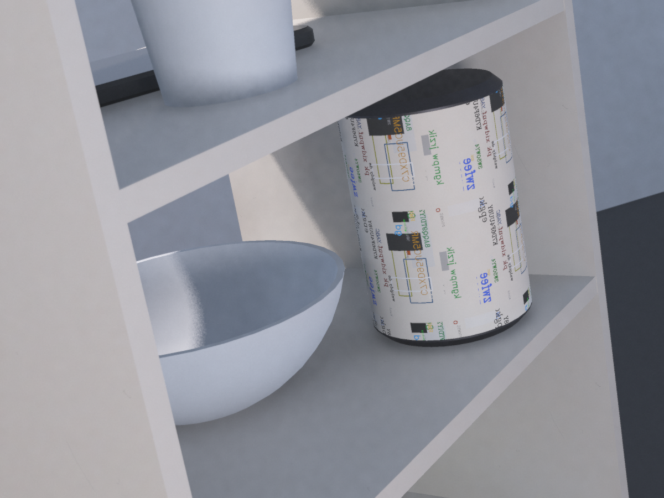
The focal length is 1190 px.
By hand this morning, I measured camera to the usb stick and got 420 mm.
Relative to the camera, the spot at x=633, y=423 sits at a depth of 2809 mm.
